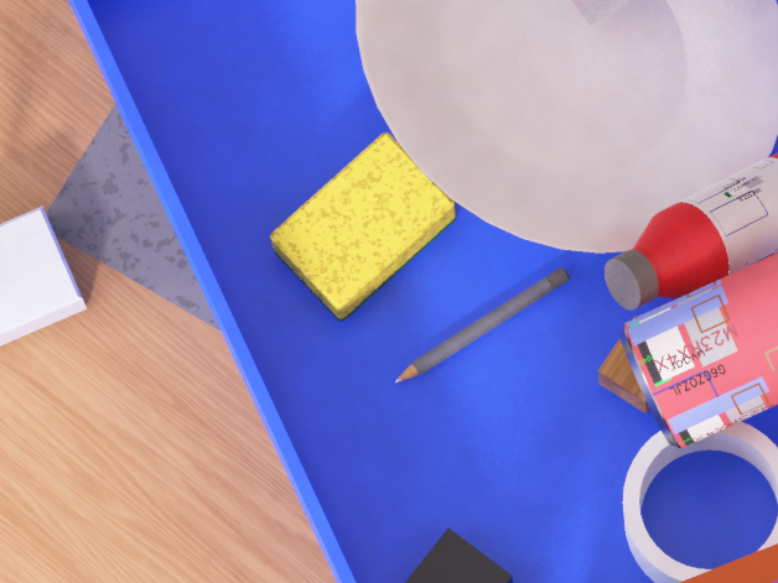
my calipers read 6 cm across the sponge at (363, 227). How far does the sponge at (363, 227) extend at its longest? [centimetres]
9 cm

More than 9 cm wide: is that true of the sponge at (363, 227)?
No

